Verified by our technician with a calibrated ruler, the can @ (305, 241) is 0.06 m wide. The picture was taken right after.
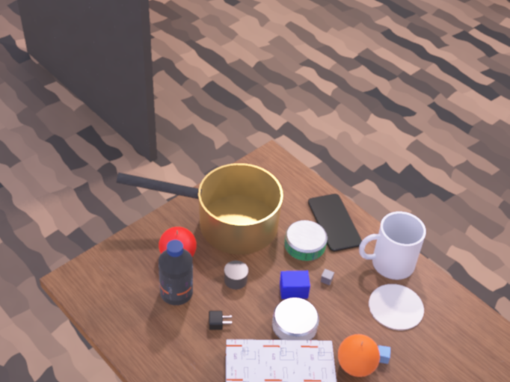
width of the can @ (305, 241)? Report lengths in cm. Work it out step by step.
True size = 6.0 cm (given)
No estimate is needed, so the answer is 6.0 cm.
